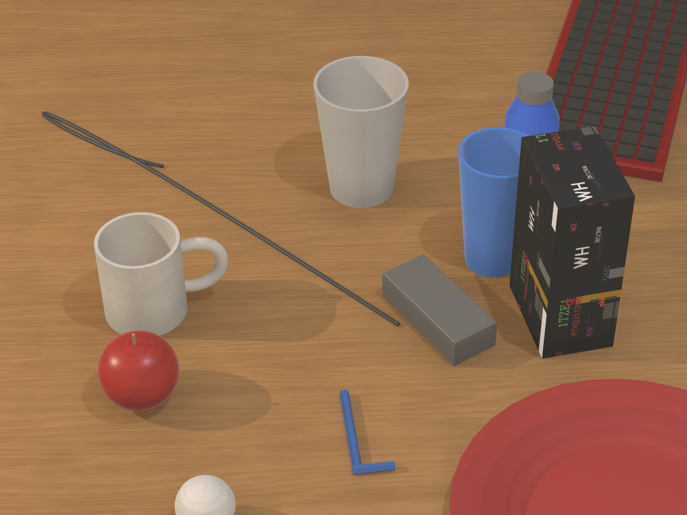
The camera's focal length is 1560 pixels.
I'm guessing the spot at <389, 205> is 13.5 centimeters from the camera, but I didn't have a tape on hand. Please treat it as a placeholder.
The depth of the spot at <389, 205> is 137.2 centimeters.
